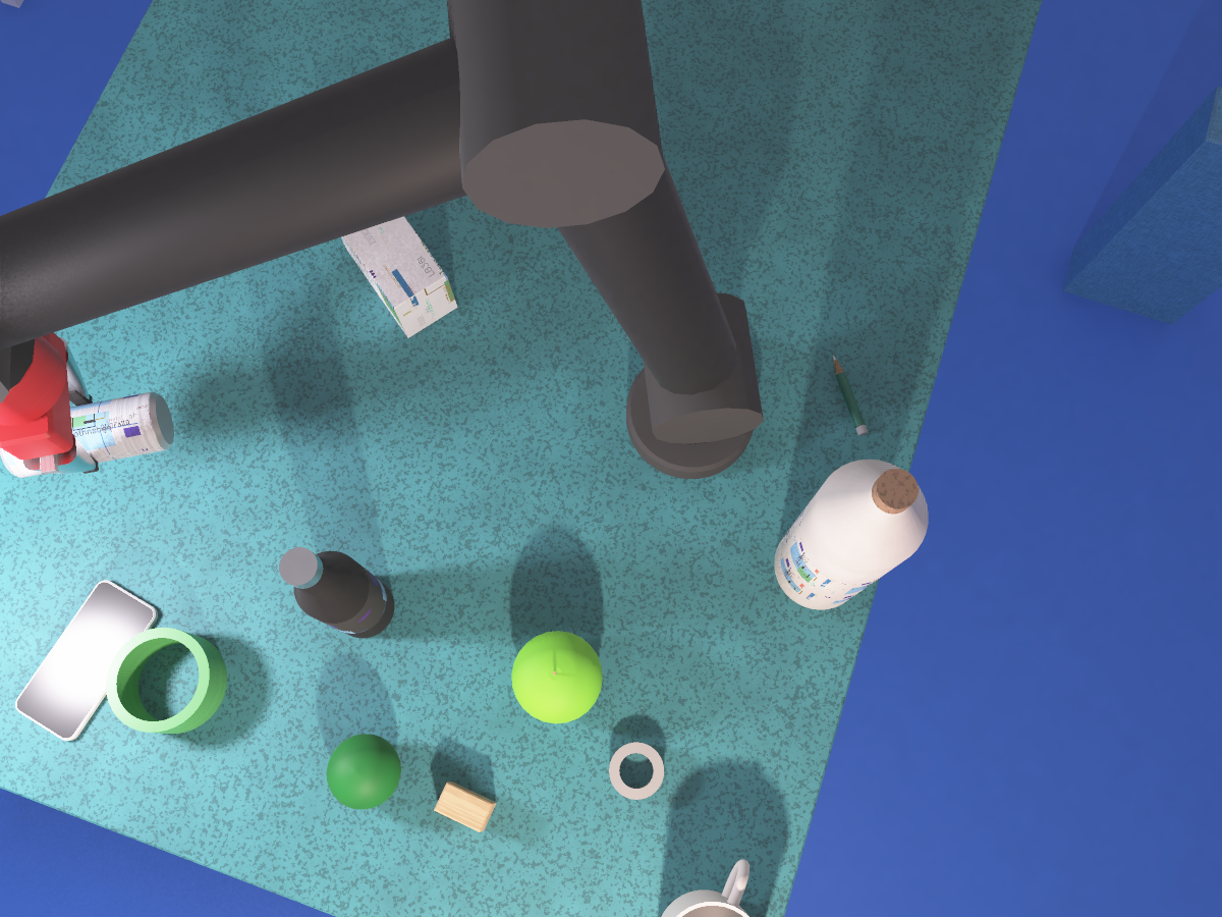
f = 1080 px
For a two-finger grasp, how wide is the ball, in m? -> 0.064 m
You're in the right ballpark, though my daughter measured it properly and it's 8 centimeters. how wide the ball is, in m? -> 0.08 m
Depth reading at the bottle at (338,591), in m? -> 1.131 m
